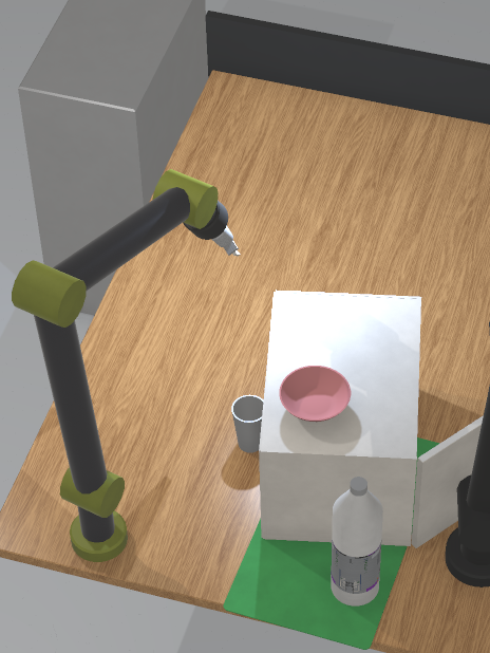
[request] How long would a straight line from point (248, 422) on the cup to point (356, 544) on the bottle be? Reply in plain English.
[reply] Around 0.41 m.
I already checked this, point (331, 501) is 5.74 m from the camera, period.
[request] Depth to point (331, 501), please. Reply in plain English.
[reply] The answer is 5.74 m.
